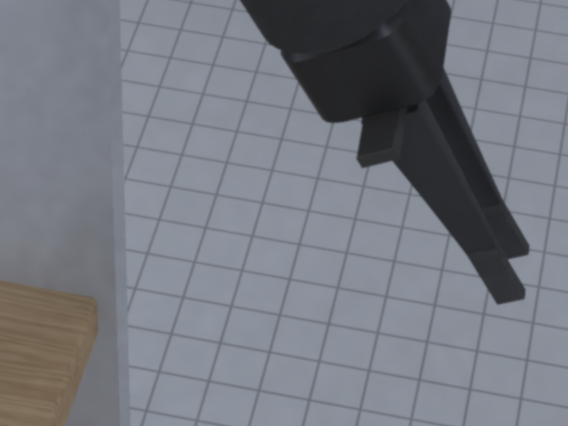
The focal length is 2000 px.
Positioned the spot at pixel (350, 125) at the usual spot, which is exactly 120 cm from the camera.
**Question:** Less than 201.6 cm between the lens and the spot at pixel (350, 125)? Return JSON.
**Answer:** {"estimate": true}

